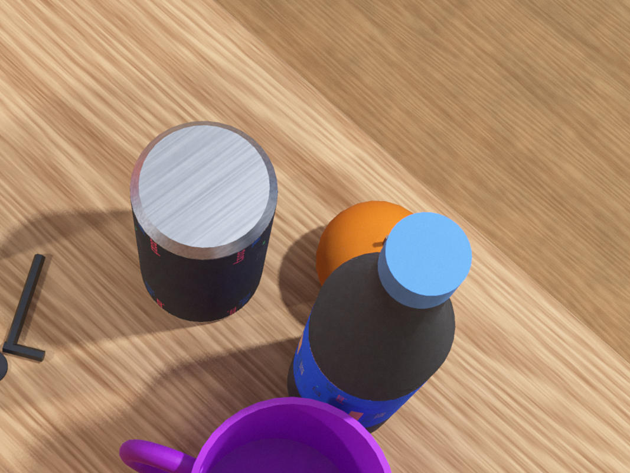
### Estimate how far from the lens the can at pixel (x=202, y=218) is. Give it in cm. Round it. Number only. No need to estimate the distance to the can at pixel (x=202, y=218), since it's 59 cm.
59

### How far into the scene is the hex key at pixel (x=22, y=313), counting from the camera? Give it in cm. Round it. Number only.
70

